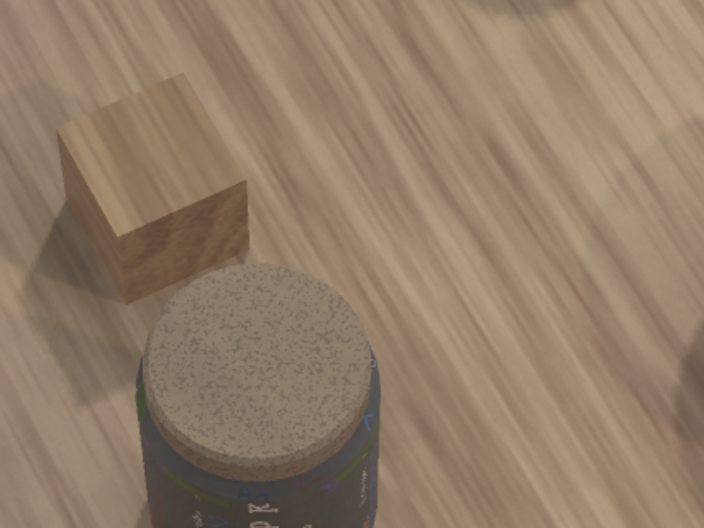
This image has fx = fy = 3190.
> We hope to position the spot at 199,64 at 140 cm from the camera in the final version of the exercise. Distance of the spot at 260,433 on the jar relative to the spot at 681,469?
18.7 cm
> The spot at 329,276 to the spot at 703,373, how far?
13.9 cm
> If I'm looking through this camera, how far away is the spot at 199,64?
119.7 cm
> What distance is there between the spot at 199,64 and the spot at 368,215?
9.1 cm
